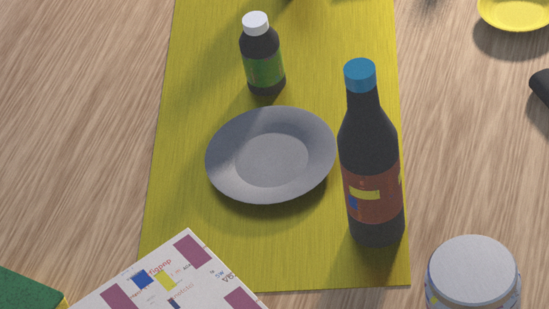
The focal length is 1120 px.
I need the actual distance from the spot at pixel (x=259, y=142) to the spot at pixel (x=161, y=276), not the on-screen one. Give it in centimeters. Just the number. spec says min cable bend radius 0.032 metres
25.3

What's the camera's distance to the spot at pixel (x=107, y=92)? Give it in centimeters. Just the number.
140.5

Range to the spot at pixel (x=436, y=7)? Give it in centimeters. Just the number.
142.8

